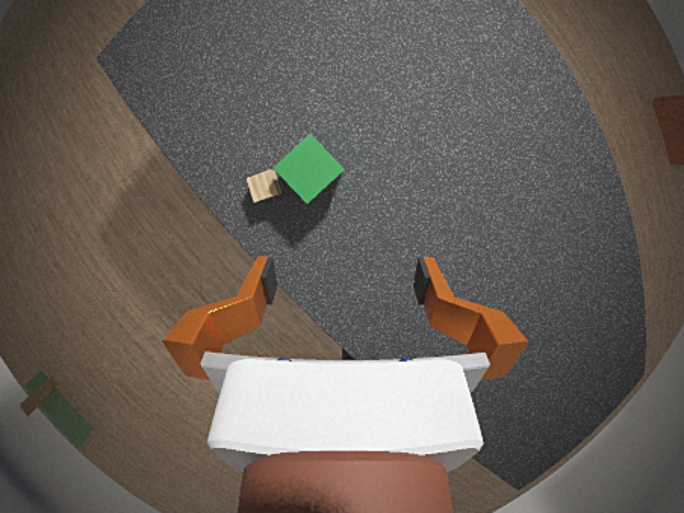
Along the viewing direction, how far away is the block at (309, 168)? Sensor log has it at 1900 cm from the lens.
1900 cm can't be right. It looks like about 34.3 cm.
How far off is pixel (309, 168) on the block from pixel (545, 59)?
51.8 cm.
